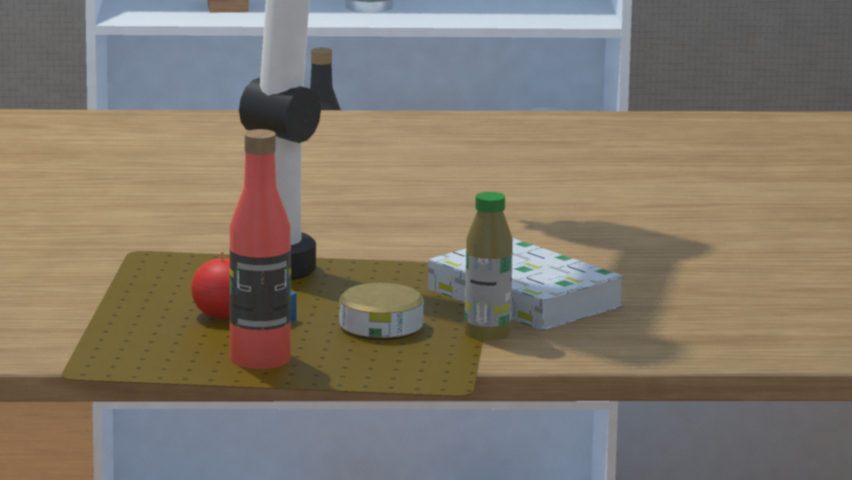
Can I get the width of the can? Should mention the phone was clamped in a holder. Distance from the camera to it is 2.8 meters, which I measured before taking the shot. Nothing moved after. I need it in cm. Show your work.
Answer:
Distance = 280.0 cm (your figure)
Endpoints: (340, 311), (423, 311)
Size in pixels = 423 - 340 = 83 px
Focal length ≈ 3180 px
Real size = distance · size in pixels / focal length = 280.0 · 83 / 3180 = 7.3 cm
